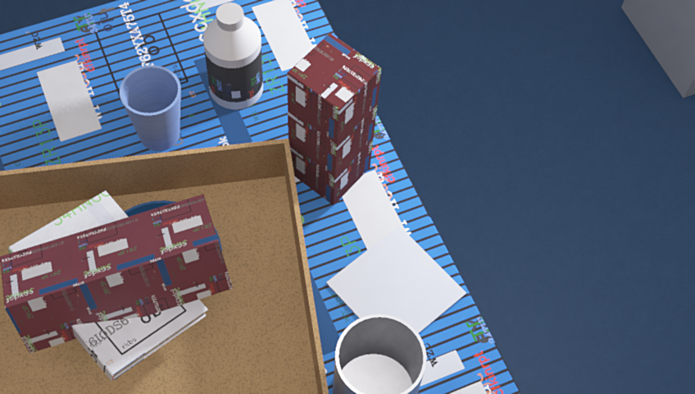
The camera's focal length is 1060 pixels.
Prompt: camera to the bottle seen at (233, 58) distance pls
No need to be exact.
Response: roughly 47 in

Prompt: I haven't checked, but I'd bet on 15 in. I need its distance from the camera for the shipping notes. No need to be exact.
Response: roughly 47 in

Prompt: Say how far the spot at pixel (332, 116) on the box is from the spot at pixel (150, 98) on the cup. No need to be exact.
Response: roughly 11 in

